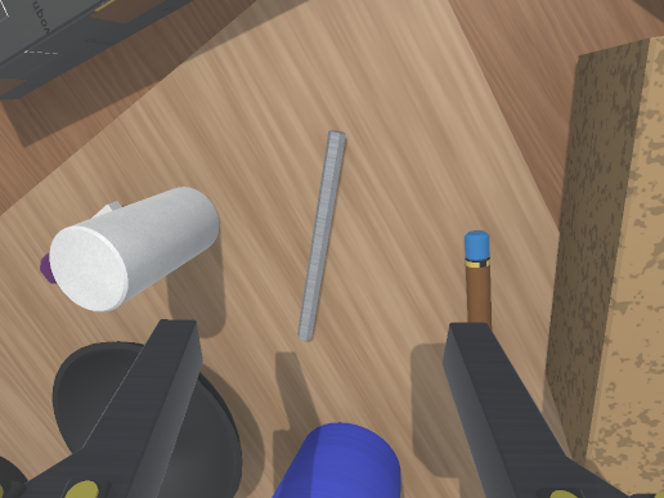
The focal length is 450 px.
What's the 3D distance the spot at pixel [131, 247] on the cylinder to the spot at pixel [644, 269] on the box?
128 millimeters
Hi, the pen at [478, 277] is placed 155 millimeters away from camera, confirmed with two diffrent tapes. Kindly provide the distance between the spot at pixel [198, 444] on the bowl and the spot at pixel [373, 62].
190 millimeters
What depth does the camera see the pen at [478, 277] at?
155 millimeters
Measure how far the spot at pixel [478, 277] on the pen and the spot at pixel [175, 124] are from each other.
124 millimeters
